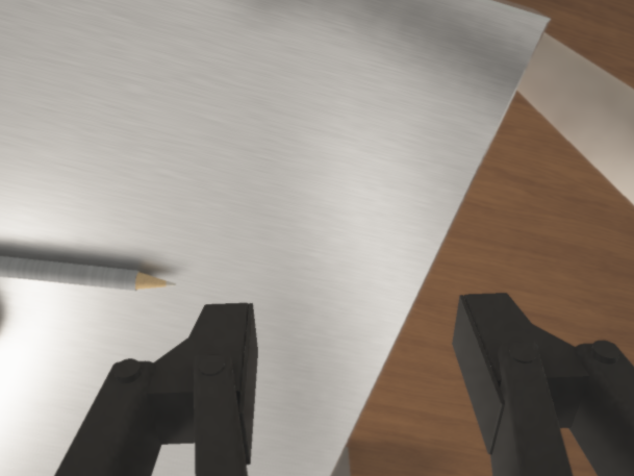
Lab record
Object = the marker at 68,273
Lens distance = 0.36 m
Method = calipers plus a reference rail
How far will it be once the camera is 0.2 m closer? 0.16 m
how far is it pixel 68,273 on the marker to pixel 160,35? Around 0.16 m
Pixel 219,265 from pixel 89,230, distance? Around 0.08 m
